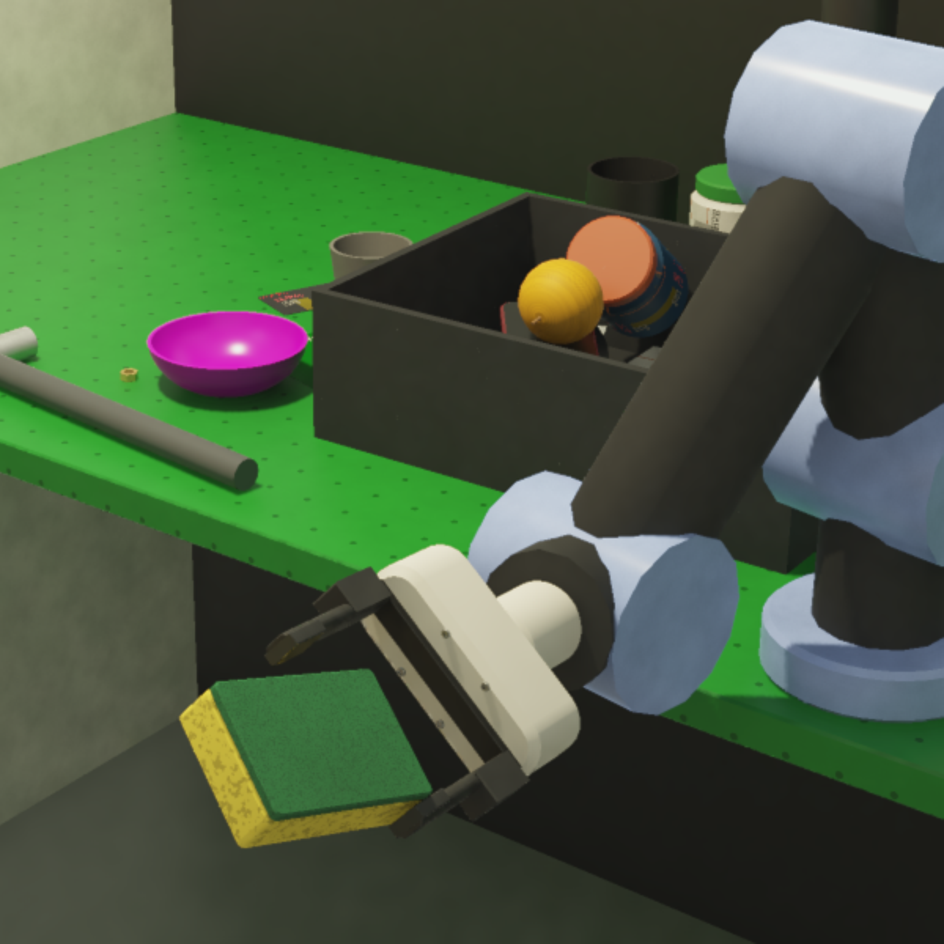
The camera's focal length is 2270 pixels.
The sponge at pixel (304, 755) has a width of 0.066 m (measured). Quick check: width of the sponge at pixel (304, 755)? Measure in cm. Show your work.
Physical span: about 6.6 cm (from the question)
So the width is 6.6 cm.
